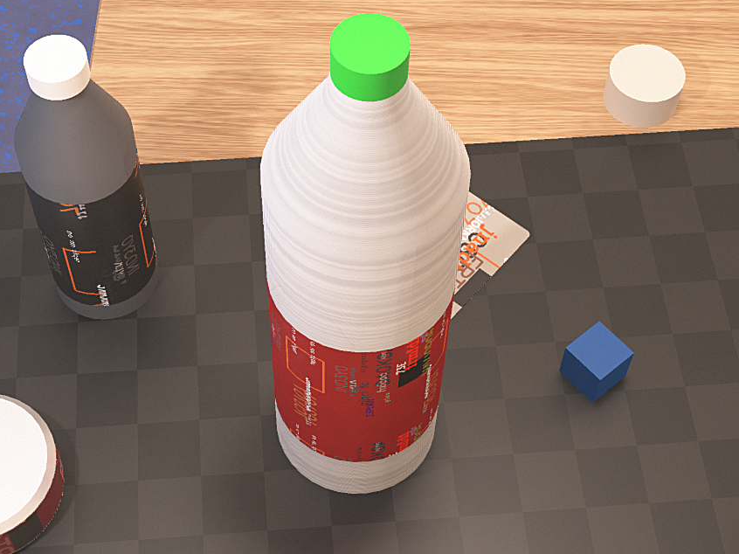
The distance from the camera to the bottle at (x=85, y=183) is 72 cm.
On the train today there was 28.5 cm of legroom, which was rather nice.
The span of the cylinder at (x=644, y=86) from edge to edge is 4.6 cm.
